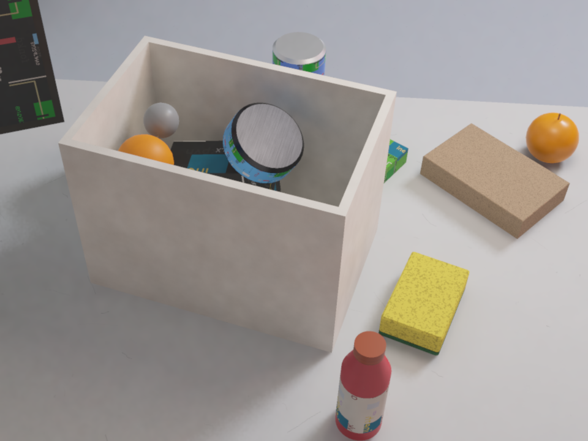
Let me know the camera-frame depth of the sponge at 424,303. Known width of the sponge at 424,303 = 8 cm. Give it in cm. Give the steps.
Physical span = 8.0 cm (as stated)
Edges: (394, 290), (454, 314)
Span in the image = √((454 − 394)² + (314 − 290)²) = 65 px
Focal length ≈ 850 px
Distance = focal length × physical span / span in the image = 850 × 8.0 / 65 = 104.6 cm
